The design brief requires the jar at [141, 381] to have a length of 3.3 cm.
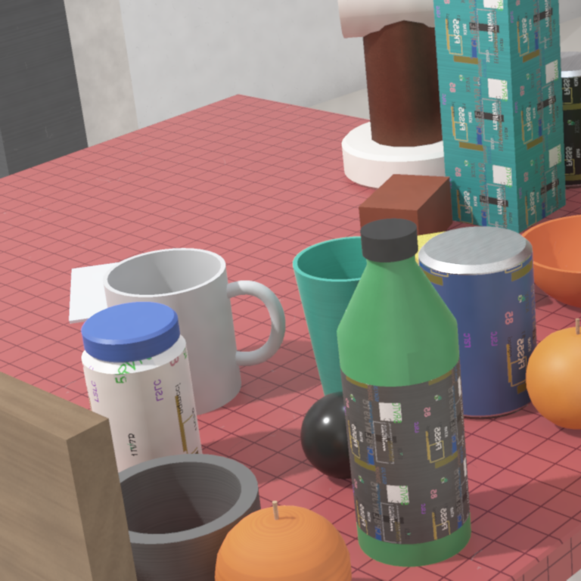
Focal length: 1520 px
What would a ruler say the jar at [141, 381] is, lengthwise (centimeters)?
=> 9.6
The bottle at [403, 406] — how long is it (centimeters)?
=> 19.6
